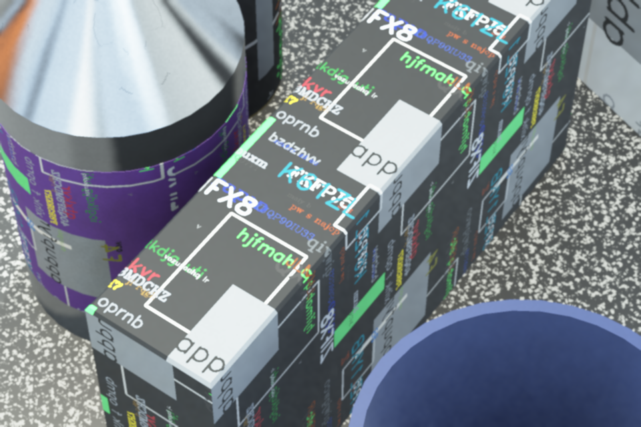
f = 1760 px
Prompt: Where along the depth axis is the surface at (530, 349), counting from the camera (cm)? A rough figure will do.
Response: Around 40 centimeters.

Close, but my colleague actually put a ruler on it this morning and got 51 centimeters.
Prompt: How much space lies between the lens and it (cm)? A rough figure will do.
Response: 51 centimeters.

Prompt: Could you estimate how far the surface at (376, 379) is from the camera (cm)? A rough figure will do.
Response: Around 48 centimeters.

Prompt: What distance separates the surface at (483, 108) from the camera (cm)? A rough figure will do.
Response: Around 58 centimeters.

